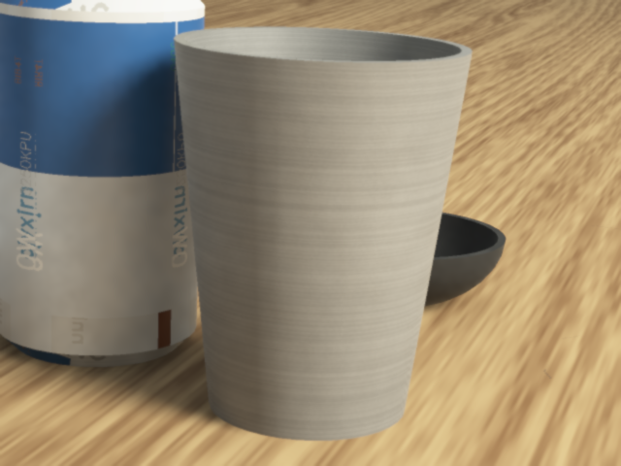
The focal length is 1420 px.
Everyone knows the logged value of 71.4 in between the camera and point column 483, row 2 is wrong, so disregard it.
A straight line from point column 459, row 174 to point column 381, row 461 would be 16.4 in long.
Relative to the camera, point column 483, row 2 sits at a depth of 78.8 in.
